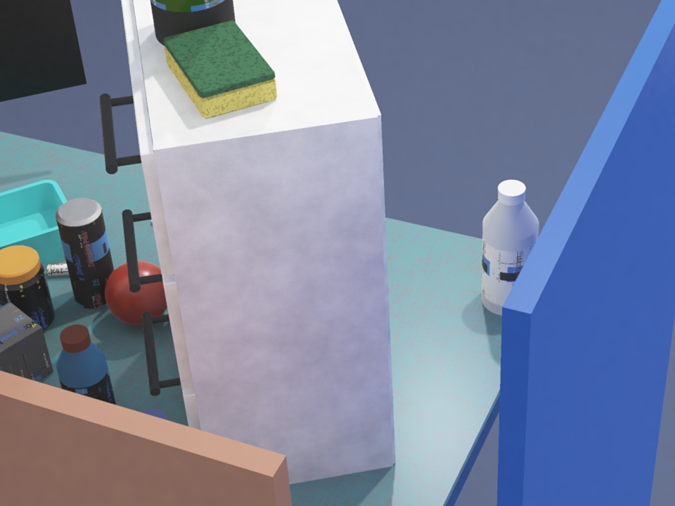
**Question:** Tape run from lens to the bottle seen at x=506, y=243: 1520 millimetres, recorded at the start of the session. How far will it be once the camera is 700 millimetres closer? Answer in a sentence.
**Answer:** That would be 820 millimetres.

